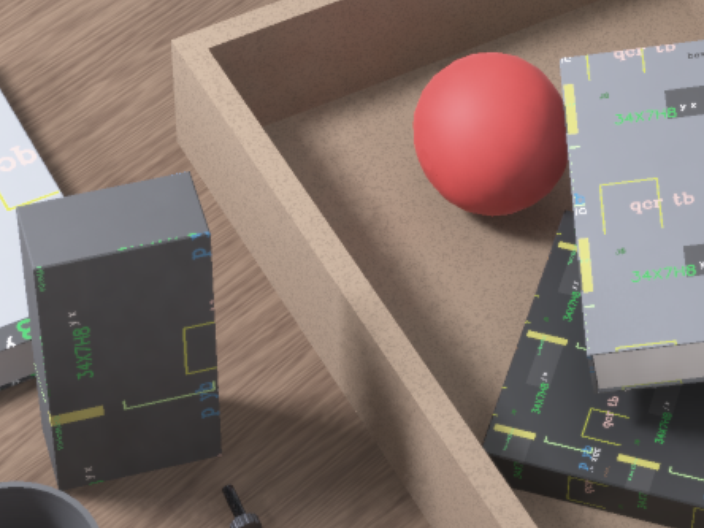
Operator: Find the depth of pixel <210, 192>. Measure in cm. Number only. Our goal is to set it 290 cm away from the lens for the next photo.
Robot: 160
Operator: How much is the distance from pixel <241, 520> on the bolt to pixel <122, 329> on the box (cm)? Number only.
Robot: 11
